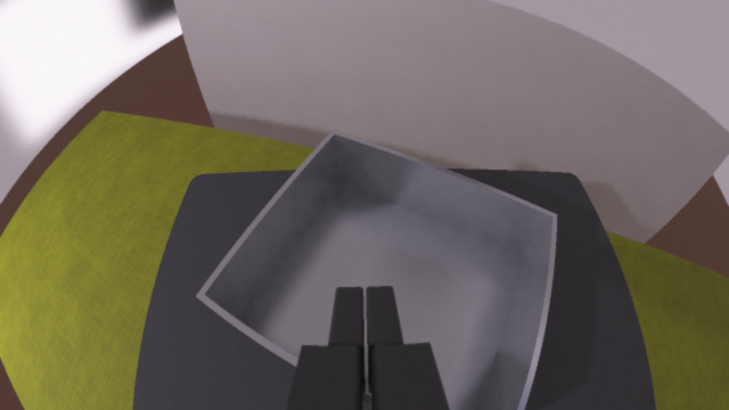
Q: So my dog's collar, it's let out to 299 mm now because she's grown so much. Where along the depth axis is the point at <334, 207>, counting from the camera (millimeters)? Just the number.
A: 312
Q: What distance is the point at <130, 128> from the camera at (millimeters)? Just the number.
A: 427
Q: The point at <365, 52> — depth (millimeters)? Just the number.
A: 594
